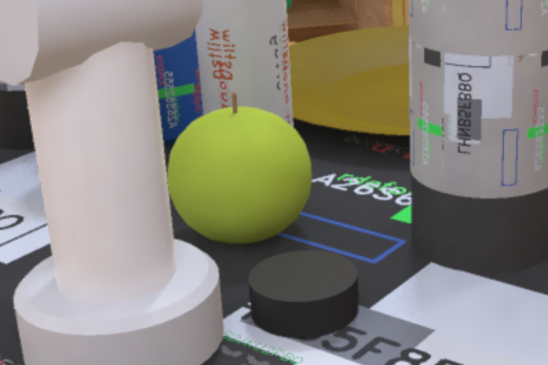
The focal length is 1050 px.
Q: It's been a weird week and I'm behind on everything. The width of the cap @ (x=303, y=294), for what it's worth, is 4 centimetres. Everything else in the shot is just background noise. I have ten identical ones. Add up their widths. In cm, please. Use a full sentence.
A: Going by the figure you gave, it's 40 cm.
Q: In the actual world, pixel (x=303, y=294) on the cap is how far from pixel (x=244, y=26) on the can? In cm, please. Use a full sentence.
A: From pixel (x=303, y=294) on the cap to pixel (x=244, y=26) on the can it is 16.4 cm.
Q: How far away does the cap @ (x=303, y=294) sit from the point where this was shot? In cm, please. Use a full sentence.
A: The range from the camera to the cap @ (x=303, y=294) is 38.8 cm.
